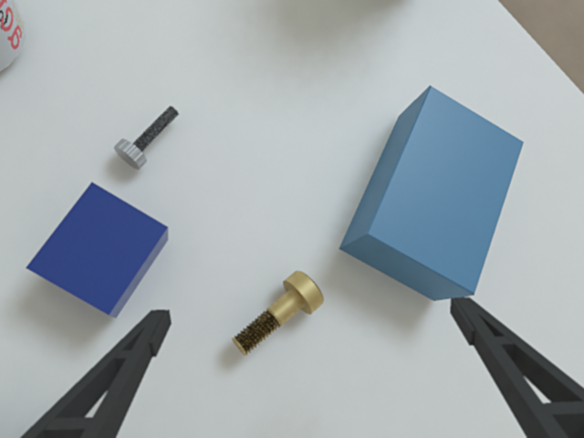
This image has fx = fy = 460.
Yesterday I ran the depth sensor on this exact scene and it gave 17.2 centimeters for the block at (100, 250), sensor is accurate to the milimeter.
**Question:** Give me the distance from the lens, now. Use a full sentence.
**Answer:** The scene depth at the block at (100, 250) is 17.2 centimeters.

